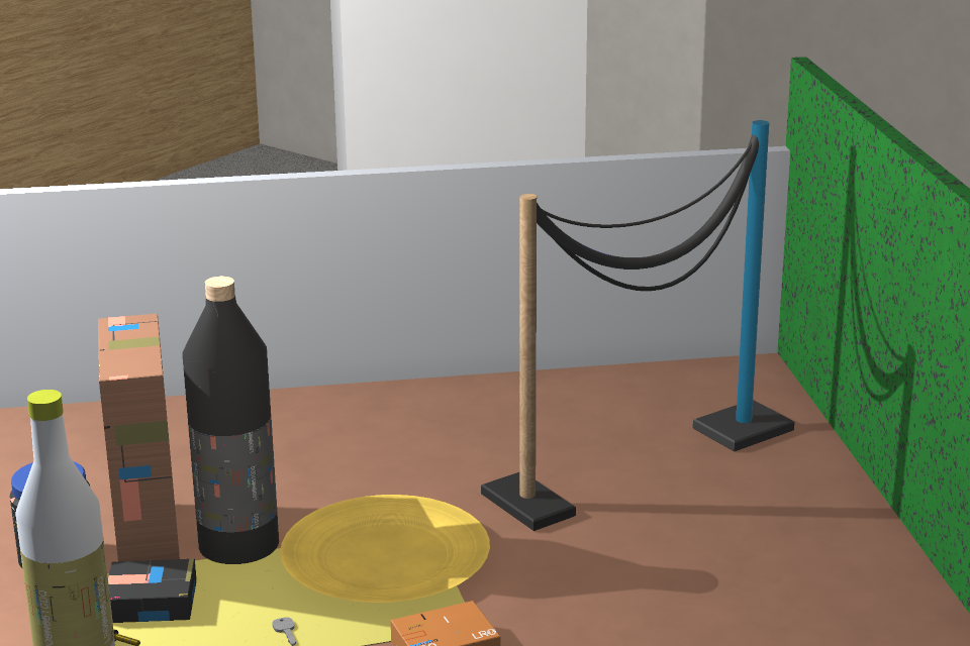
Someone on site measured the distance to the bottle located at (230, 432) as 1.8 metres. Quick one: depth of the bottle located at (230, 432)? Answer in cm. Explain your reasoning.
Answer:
Distance = 180.0 cm (as stated)
Answer: 180.0 cm
